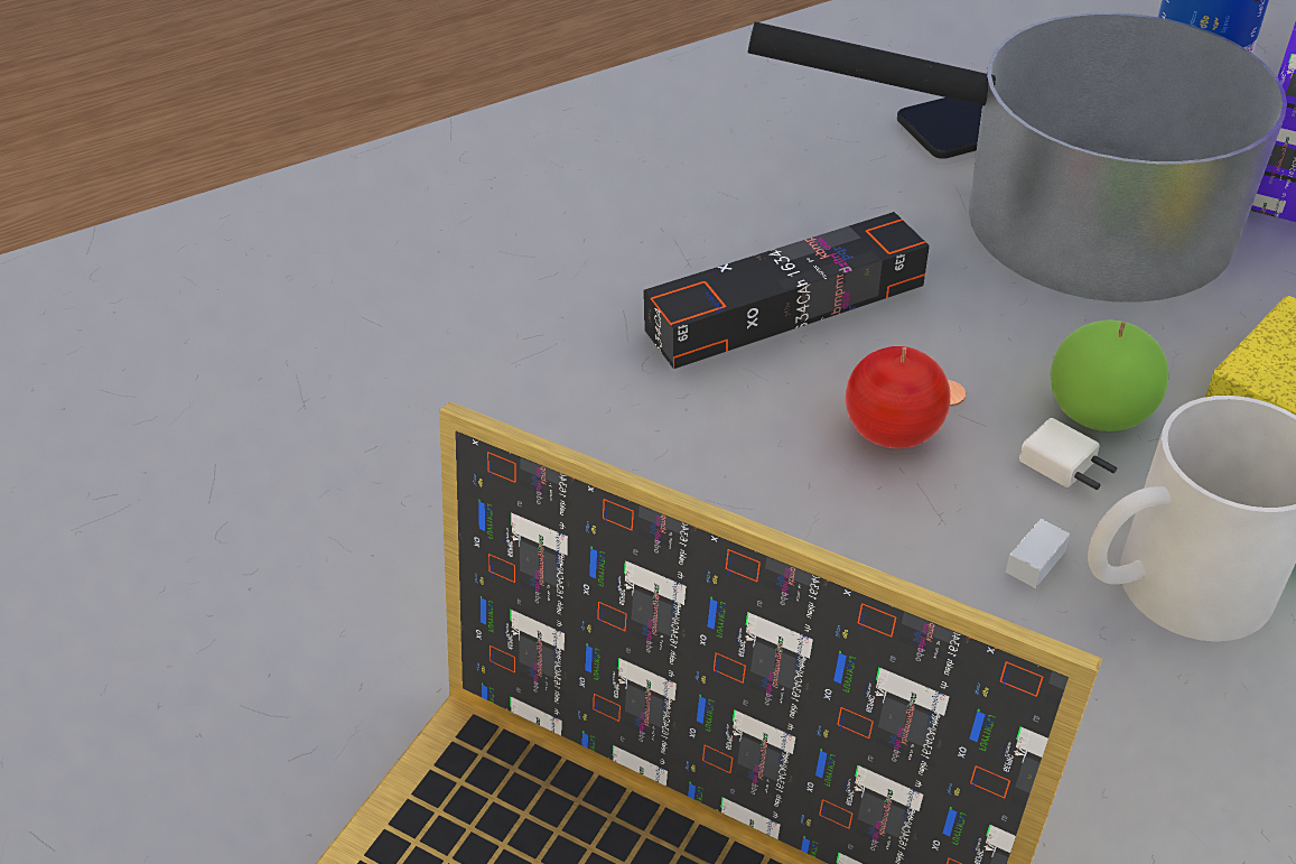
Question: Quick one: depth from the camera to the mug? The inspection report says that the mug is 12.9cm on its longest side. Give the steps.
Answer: True size ≈ 12.9 cm (your figure)
Opposite edges: (1151, 619), (1288, 412)
Size in the image = √((1288 - 1151)² + (619 - 412)²) = 248 px
Focal length ≈ 1430 px
Distance = focal length · true size / size in the image = 1430 · 12.9 / 248 = 74.4 cm
